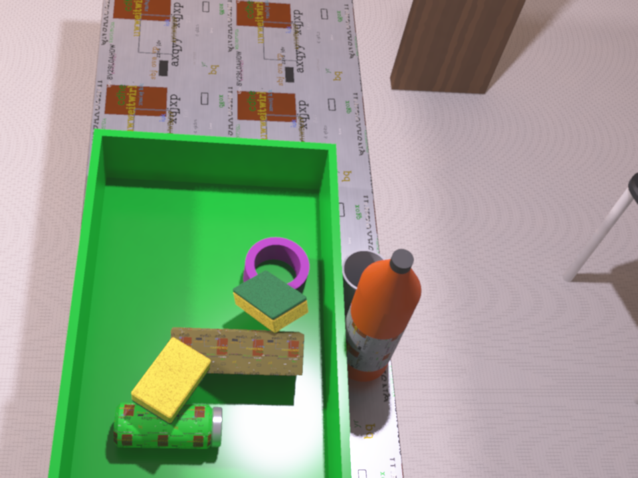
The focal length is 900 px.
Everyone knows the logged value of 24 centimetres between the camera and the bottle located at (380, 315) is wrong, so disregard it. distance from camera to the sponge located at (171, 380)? 126 centimetres.
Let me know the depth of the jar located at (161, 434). 128 centimetres.
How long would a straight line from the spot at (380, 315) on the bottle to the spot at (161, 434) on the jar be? 36 centimetres.
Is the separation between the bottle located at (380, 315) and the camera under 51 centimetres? No.
